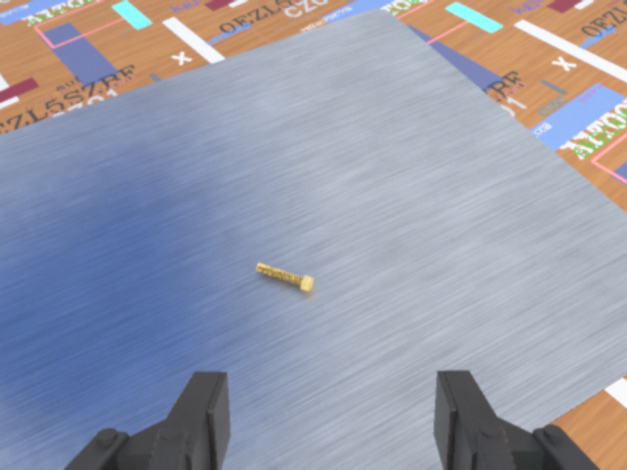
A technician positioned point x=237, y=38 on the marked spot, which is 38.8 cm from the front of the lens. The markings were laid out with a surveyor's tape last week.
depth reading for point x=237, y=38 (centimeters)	38.8
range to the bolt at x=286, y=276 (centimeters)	25.2
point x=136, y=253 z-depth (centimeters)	27.5
